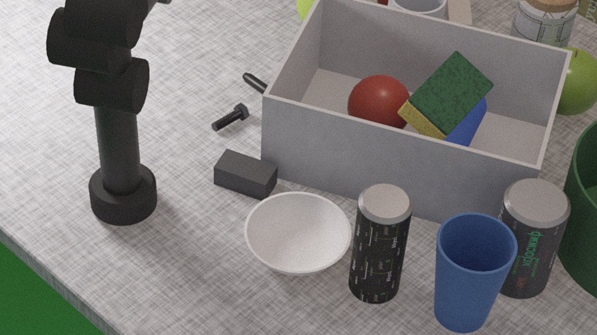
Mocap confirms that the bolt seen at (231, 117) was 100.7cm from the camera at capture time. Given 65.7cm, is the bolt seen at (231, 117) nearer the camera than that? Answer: no
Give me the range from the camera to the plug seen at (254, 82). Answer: about 104.2cm
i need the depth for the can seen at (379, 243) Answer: about 82.5cm
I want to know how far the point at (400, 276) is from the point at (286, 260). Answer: about 9.4cm
